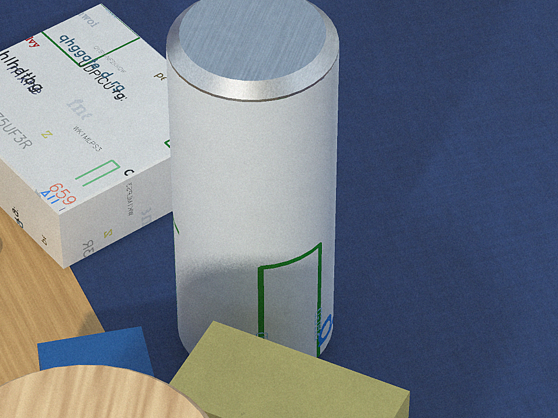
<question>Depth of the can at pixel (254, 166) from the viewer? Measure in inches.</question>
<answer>29.5 inches</answer>
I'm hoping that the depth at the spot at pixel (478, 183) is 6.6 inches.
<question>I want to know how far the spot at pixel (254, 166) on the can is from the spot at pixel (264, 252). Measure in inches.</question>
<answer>1.5 inches</answer>
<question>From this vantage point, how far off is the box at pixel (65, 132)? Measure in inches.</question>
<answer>34.3 inches</answer>
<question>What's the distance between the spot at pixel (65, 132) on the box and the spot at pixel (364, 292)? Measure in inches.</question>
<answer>4.8 inches</answer>
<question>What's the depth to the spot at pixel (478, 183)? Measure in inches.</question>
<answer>35.2 inches</answer>
